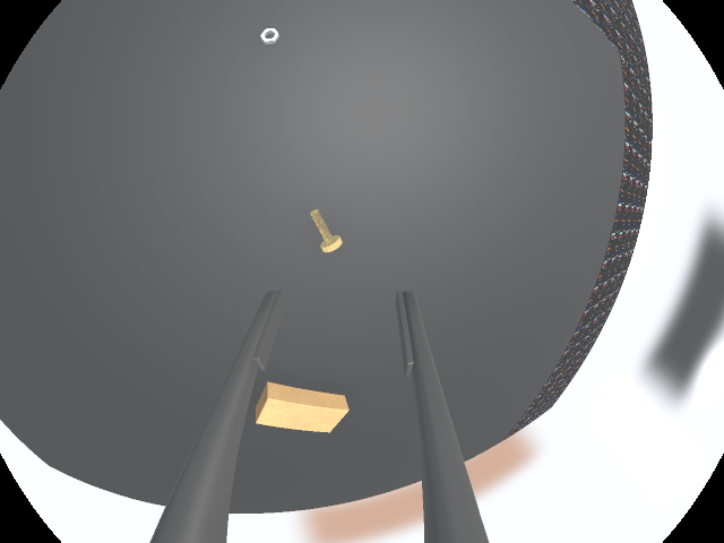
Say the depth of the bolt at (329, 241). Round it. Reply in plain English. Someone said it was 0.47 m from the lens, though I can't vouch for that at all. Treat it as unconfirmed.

The depth of the bolt at (329, 241) is 0.16 m.

